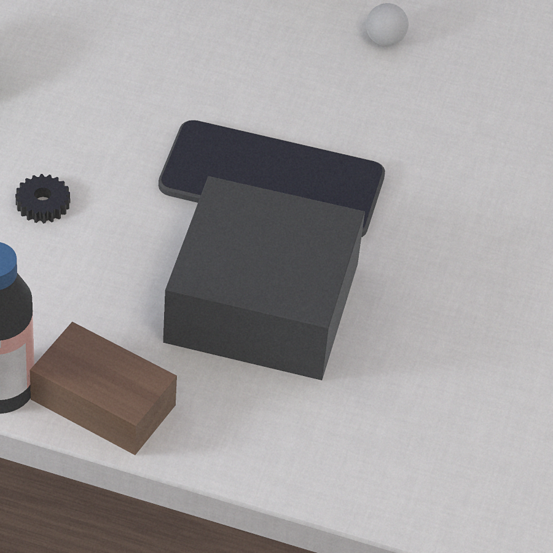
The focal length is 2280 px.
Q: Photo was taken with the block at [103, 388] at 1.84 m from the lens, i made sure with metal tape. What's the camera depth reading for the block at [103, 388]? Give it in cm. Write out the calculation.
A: Distance = 184.0 cm (as stated)
So the depth is 184.0 cm.
